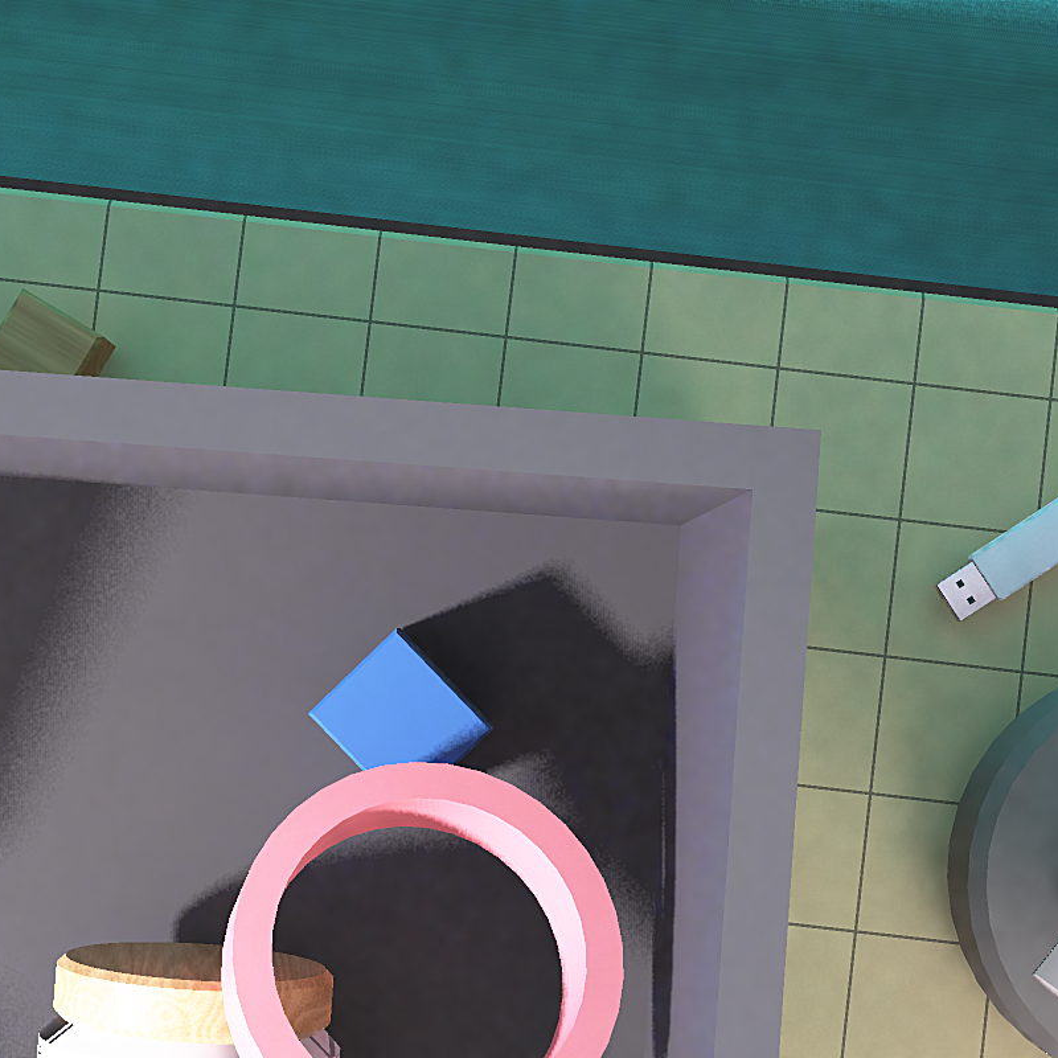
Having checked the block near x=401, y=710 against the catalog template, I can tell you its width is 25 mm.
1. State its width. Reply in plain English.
Edge to edge, the block near x=401, y=710 spans 25 mm.
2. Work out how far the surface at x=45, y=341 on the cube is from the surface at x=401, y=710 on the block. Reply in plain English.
The straight-line distance between the surface at x=45, y=341 on the cube and the surface at x=401, y=710 on the block is 102 mm.
